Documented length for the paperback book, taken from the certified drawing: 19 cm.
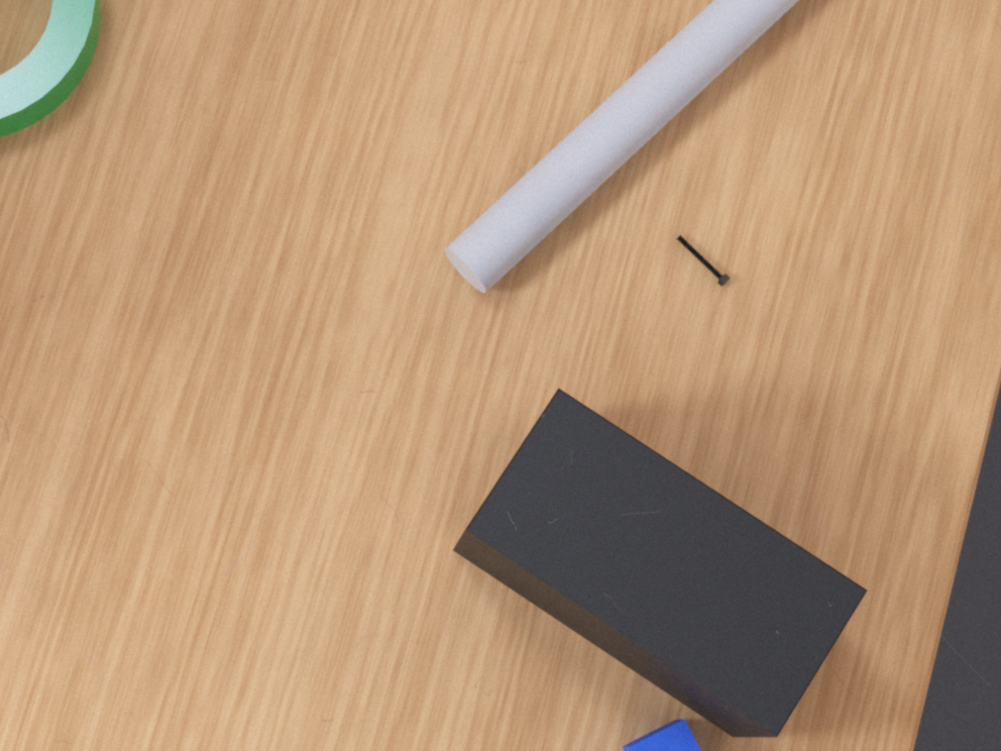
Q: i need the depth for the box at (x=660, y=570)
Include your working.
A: Actual size ~ 13.5 cm
Edges: (505, 470), (815, 673)
Apparent size = sqrt((815 - 505)**2 + (673 - 470)**2) = 371 px
Focal length ~ 2130 px
Depth = focal length * actual size / apparent size = 2130 * 13.5 / 371 = 77.5 cm
